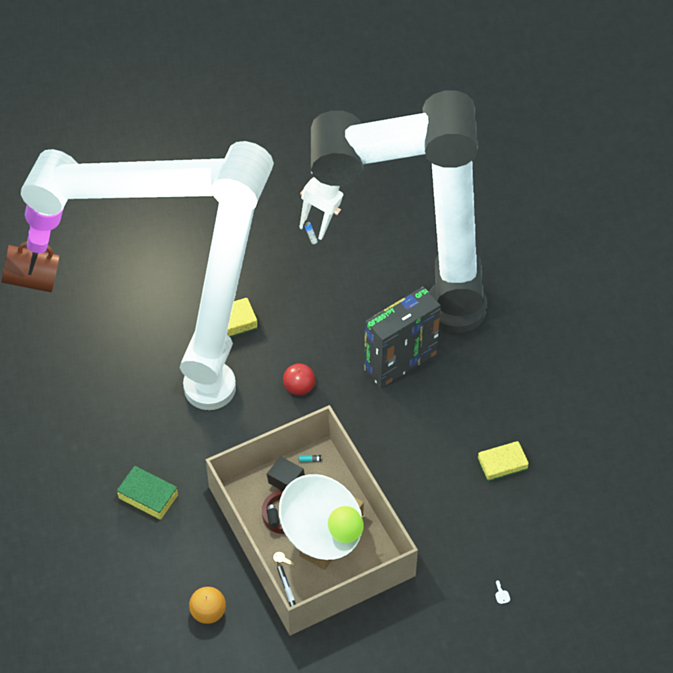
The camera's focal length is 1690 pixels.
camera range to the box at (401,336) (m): 3.75
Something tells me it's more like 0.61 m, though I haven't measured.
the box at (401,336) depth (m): 3.75
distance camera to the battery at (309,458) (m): 3.75
